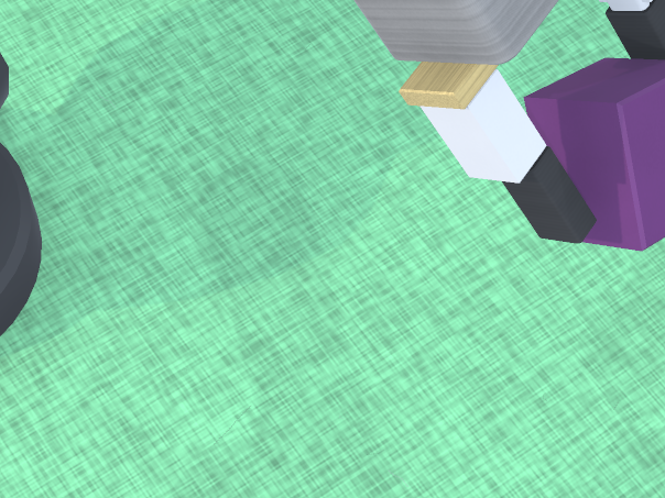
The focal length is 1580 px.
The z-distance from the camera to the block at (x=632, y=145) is 43.5 centimetres.
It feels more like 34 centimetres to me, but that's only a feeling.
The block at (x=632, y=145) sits 43.5 centimetres from the camera.
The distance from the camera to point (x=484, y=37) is 39.2 centimetres.
